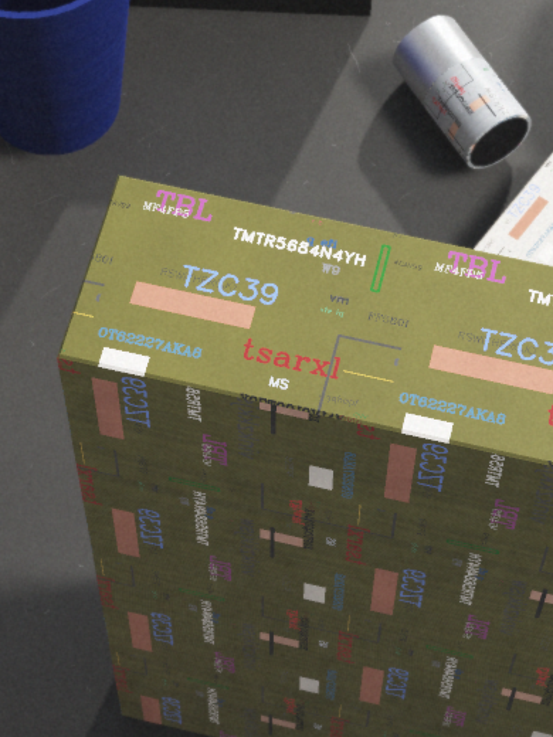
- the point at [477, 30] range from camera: 0.95 m
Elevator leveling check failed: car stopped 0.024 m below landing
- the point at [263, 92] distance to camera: 0.93 m
